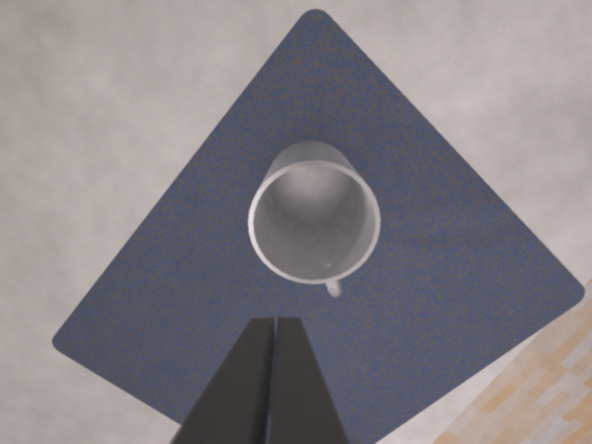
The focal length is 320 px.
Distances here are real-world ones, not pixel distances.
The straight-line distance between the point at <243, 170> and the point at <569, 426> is 203 cm.
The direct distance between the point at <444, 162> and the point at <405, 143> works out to 4 cm.
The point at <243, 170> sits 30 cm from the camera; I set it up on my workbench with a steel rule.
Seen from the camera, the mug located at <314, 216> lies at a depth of 31 cm.
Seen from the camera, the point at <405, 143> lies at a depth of 29 cm.
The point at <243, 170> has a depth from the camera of 30 cm.
